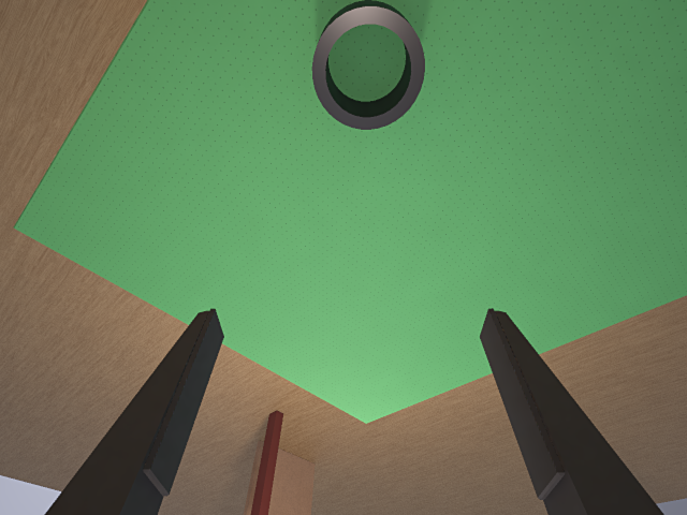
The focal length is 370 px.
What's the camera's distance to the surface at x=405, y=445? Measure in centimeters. The depth is 258.1 centimeters.
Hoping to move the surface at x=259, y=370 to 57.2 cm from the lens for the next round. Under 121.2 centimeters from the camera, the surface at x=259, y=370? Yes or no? no
